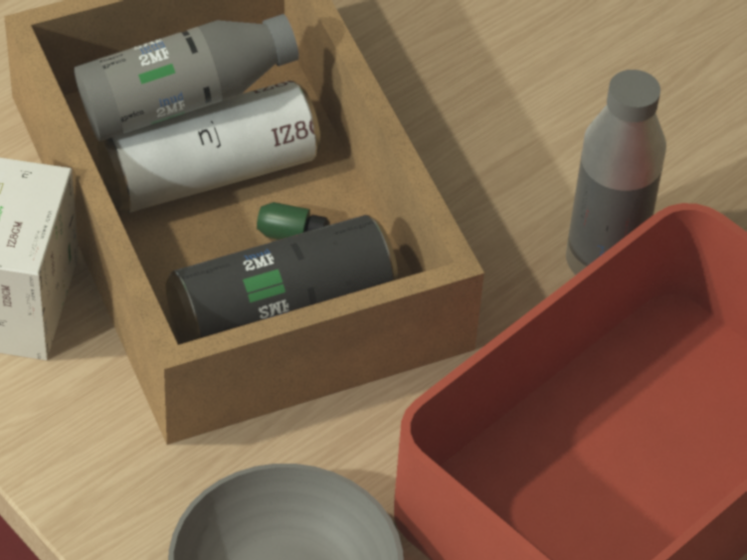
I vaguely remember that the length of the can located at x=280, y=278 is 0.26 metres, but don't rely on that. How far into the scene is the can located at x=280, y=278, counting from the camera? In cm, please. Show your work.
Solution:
Actual size ≈ 13.9 cm
Opposite edges: (169, 309), (390, 244)
Size in pixels = √((390 − 169)² + (309 − 244)²) = 230 px
Focal length ≈ 2600 px
Distance from the camera = focal length × actual size / size in pixels = 2600 × 13.9 / 230 = 157.1 cm
